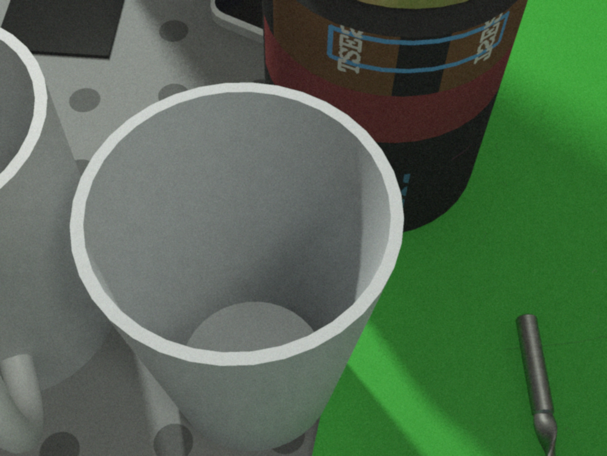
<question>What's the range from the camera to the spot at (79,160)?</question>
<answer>33 centimeters.</answer>
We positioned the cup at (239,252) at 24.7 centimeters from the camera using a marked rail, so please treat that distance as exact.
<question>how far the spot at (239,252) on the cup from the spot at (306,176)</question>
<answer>4.3 centimeters.</answer>
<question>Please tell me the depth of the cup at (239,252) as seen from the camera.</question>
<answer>24.7 centimeters.</answer>
